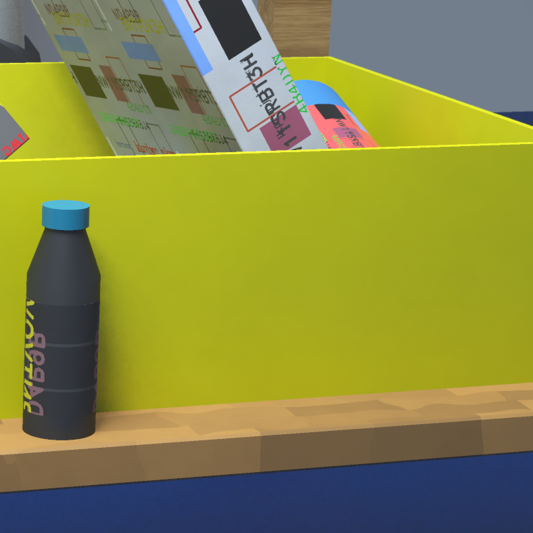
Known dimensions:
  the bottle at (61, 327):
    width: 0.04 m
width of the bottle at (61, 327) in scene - 0.04 m
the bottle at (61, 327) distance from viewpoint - 1.34 m
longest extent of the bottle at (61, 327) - 0.13 m
